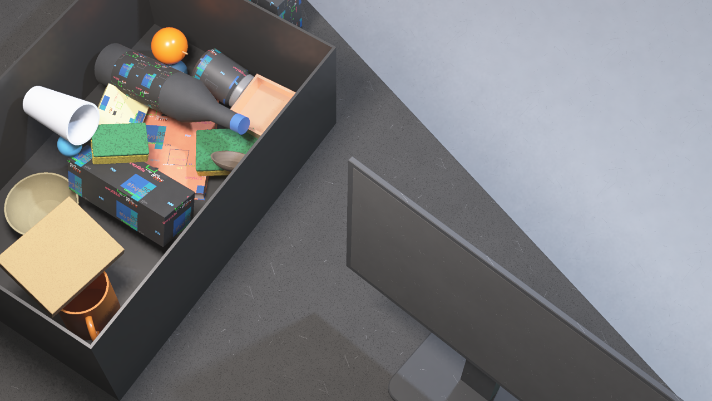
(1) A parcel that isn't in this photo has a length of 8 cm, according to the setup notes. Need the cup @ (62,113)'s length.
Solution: 12 cm
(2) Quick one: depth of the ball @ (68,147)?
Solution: 170 cm
